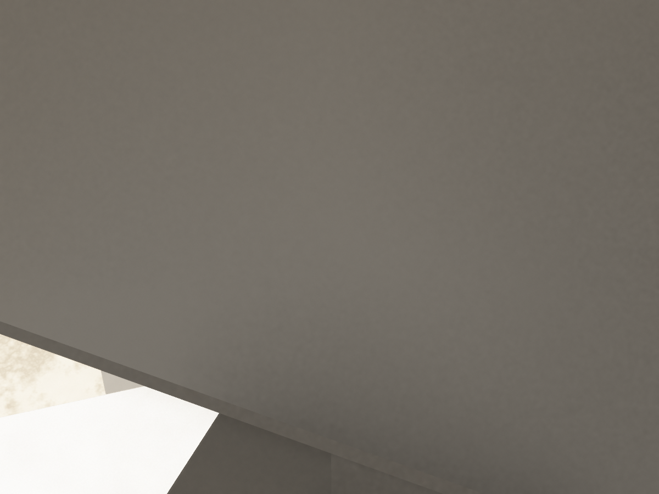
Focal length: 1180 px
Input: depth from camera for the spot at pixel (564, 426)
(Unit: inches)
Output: Roughly 17.6 in.
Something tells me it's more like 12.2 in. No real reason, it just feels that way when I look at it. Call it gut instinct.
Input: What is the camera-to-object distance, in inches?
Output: The depth is 17.6 in.
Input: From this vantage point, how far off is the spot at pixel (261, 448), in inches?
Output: Roughly 24 in from the viewpoint.
